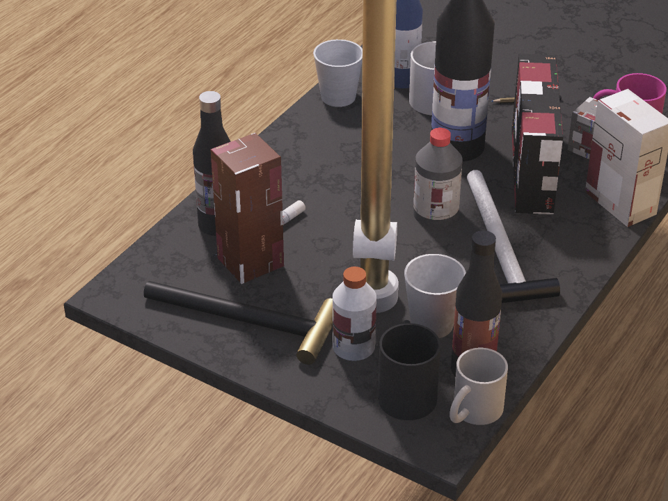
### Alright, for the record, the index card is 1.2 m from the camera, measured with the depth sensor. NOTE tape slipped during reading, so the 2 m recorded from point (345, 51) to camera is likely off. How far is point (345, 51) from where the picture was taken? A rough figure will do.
Approx. 2.5 m

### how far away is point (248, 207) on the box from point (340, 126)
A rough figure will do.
Approx. 0.4 m

